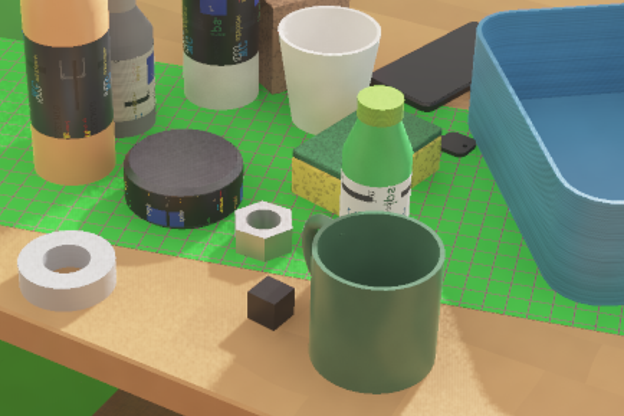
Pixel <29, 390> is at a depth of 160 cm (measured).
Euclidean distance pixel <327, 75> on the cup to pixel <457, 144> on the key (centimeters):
9.9
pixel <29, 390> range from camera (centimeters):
160
